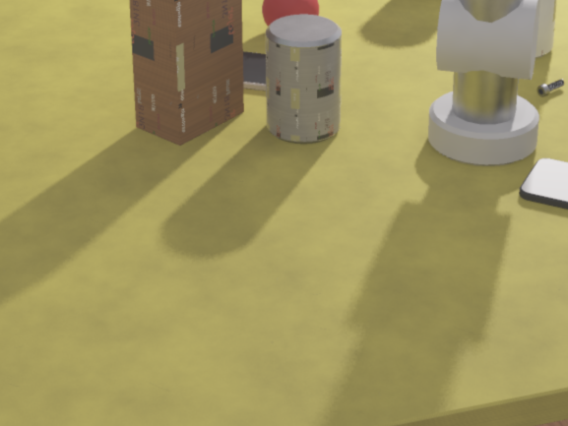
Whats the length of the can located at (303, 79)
~12 cm.
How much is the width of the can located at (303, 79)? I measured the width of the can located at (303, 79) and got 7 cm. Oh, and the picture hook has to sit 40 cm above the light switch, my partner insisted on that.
7 cm.
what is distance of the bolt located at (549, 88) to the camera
~144 cm.
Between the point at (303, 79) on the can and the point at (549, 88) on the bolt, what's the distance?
~28 cm.
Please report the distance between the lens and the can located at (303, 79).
~133 cm.
